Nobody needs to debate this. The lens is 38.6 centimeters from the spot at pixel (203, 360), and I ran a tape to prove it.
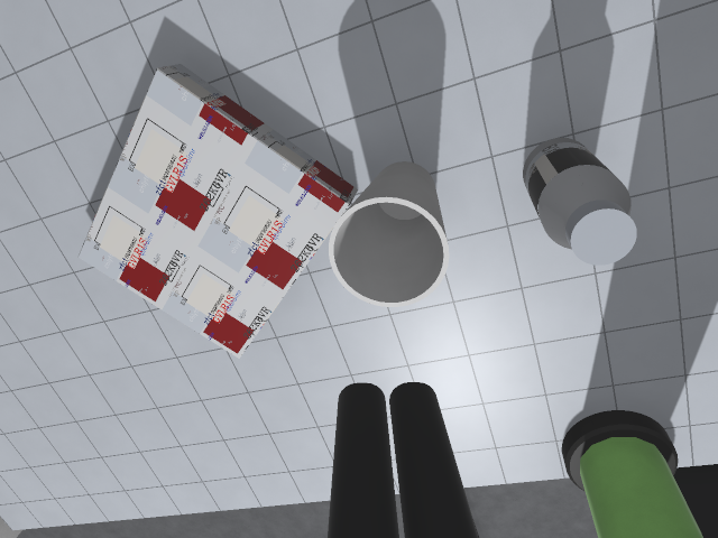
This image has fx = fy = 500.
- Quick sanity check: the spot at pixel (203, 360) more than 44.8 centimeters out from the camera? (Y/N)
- N.
